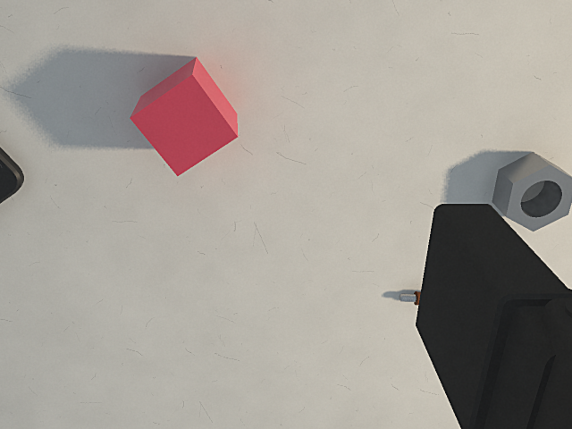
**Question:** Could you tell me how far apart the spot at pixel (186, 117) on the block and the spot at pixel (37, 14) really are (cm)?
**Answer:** 9.5 cm

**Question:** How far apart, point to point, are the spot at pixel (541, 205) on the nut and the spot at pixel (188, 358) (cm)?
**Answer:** 25.6 cm

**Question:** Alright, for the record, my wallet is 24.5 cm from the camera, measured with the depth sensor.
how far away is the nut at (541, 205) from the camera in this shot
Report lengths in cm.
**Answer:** 34.8 cm

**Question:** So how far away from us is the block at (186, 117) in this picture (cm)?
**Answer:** 27.1 cm

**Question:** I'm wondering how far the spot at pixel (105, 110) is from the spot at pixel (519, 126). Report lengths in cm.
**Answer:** 24 cm

